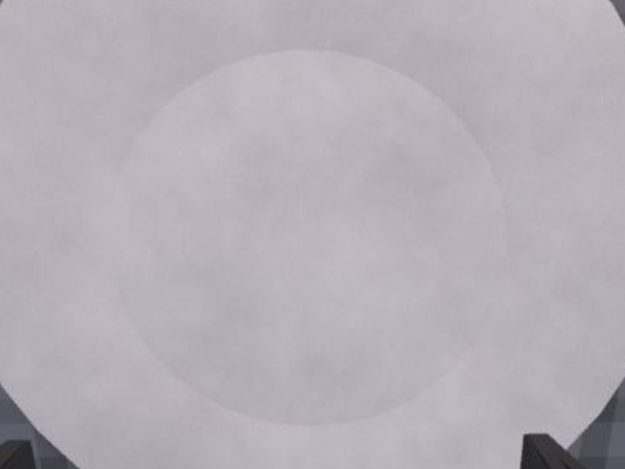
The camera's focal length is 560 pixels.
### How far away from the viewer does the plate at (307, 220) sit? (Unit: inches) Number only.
8.4

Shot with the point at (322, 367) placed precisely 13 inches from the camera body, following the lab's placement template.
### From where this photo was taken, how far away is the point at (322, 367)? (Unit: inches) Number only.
13

